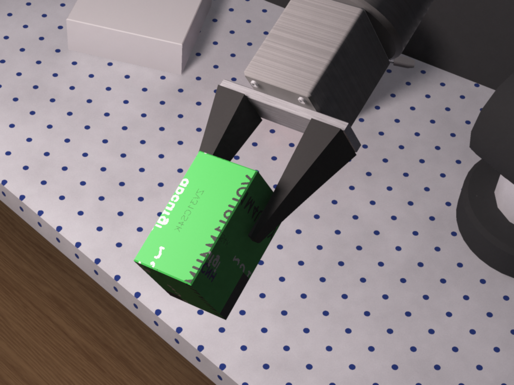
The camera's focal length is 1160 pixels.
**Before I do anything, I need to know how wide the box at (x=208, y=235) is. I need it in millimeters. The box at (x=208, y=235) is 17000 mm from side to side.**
I think there's been a mix-up: it looks like 62 mm, not 17000 mm.

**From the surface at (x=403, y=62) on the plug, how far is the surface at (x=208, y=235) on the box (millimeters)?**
roughly 567 mm

